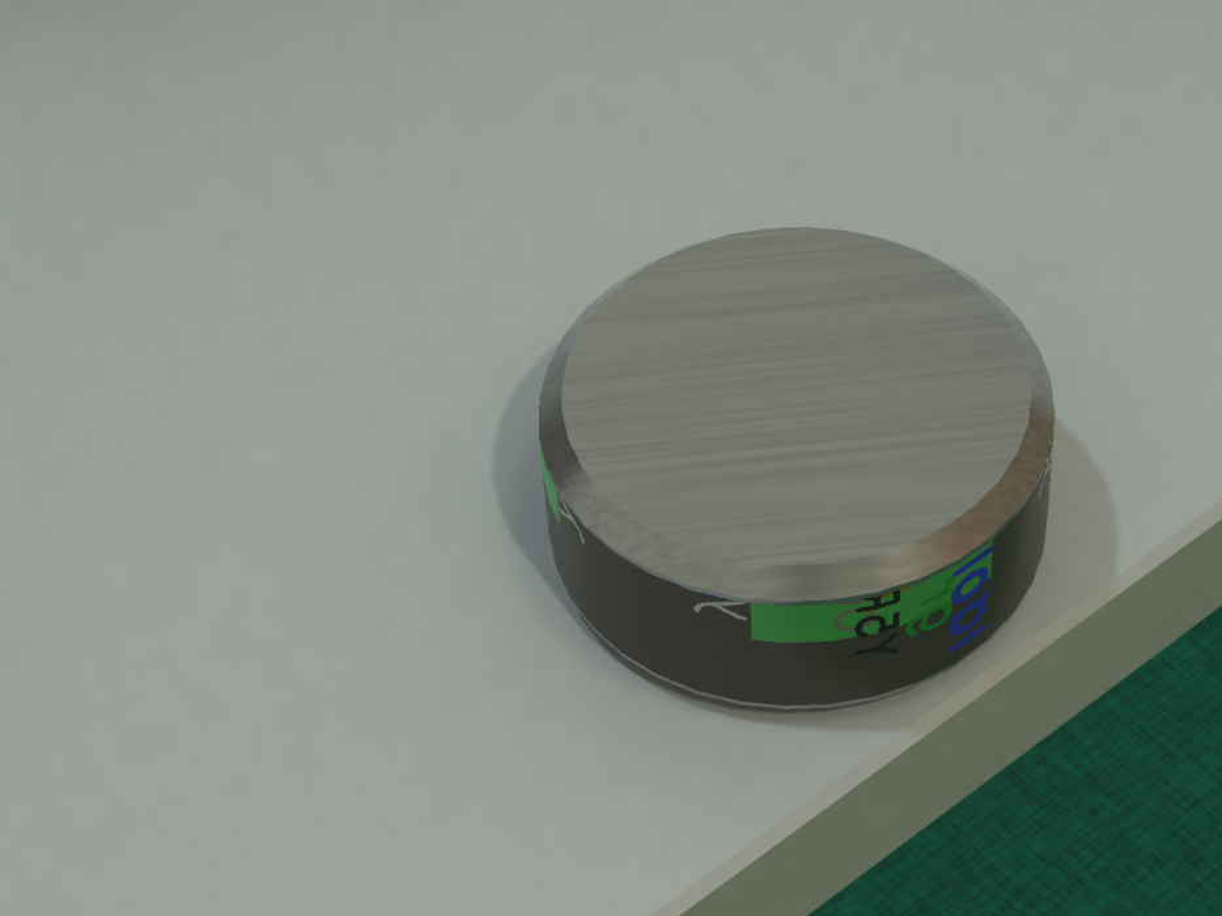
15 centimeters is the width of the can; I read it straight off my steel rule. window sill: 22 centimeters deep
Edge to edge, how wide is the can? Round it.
The width across the can works out to 15 centimeters.
